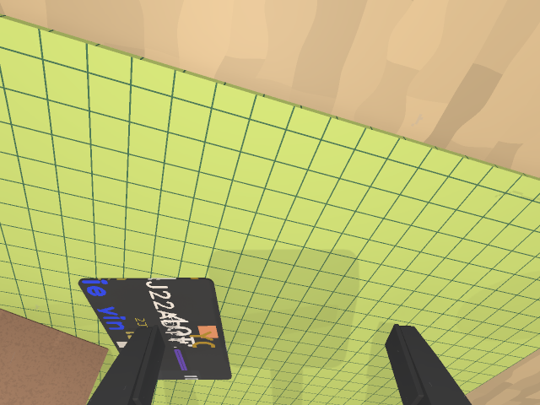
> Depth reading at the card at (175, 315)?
14.1 centimeters
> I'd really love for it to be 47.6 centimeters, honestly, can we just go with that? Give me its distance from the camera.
14.1 centimeters
